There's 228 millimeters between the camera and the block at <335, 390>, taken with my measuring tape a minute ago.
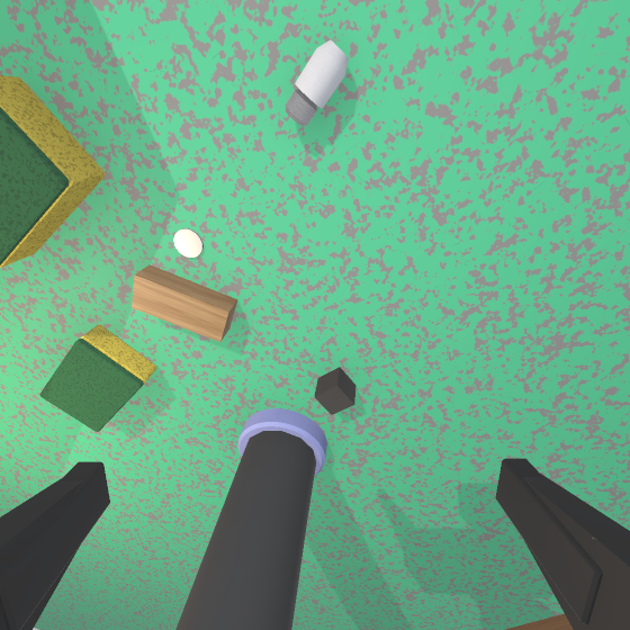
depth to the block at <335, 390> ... 228 millimeters
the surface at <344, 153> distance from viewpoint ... 173 millimeters
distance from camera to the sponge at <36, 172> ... 168 millimeters
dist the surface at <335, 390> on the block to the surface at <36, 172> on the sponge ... 204 millimeters
